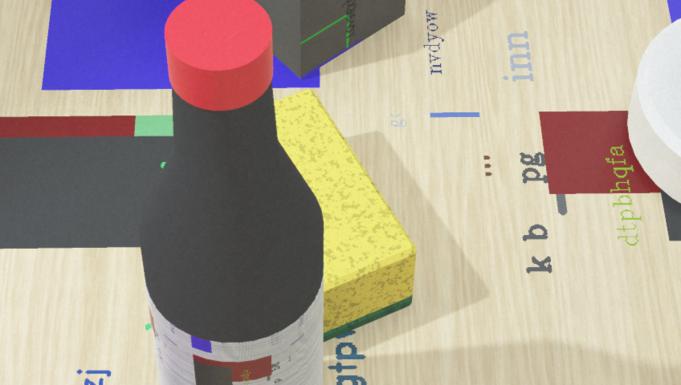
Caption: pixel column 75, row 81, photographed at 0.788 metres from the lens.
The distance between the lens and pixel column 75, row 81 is 0.788 metres.
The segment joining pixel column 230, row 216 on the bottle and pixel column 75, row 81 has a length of 0.29 metres.
